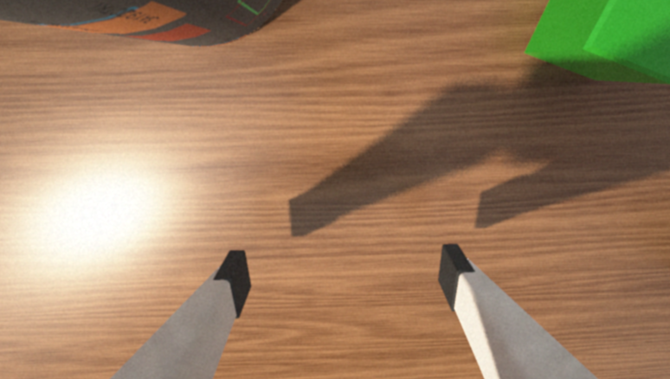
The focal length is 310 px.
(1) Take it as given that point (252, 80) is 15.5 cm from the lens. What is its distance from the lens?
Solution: 15.5 cm.
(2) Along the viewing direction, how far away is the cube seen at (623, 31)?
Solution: ~10.9 cm.
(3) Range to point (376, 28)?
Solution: ~14.7 cm.
